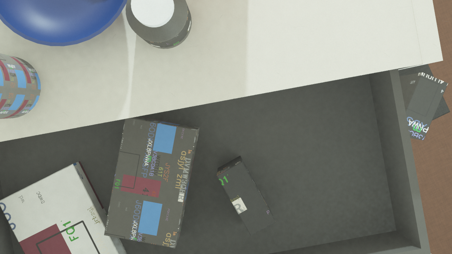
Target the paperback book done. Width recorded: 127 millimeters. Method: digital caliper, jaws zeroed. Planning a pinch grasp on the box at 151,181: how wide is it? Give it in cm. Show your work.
Depth ≈ 67.4 cm
Opposite edges: (115, 174), (188, 188)
Size in the image = √((188 − 115)² + (188 − 174)²) = 74 px
Focal length ≈ 700 px
Physical size = depth × size in the image / focal length = 67.4 × 74 / 700 = 7.1 cm
